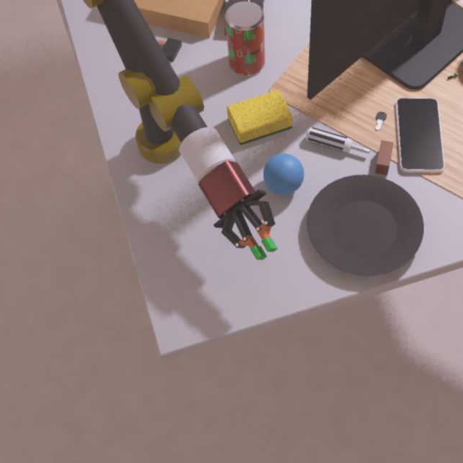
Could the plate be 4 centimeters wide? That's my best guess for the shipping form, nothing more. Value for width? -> 18 centimeters
